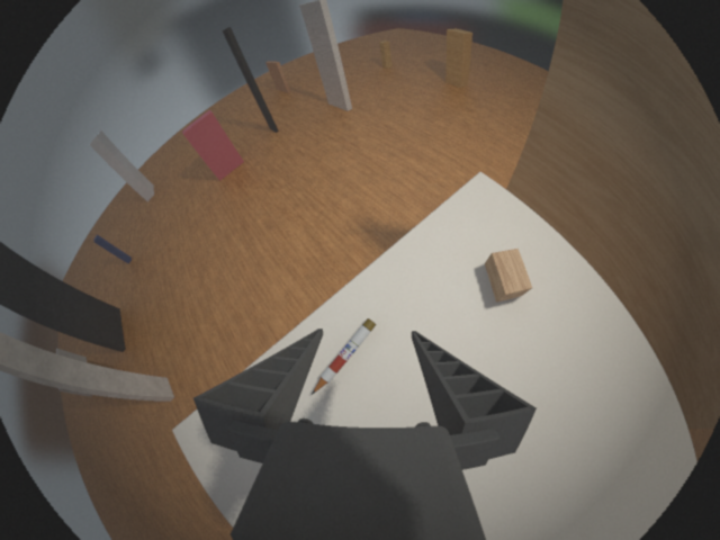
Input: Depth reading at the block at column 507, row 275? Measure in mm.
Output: 292mm.
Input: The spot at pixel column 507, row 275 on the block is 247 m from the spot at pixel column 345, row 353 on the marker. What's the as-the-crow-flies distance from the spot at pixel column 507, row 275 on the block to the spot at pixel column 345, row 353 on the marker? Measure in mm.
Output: It looks closer to 247mm, so I'd double-check that 247 m.
